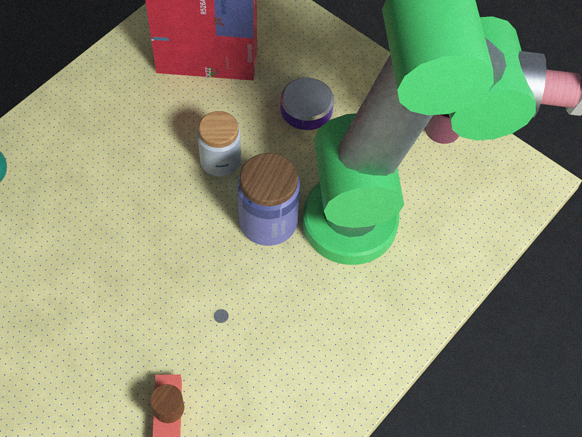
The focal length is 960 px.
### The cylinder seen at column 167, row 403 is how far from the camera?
Roughly 4.1 feet.

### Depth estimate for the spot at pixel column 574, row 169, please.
Roughly 7.4 feet.

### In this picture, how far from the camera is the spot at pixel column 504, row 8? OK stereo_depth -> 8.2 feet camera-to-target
8.2 feet.

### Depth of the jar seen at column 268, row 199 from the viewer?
Roughly 4.3 feet.

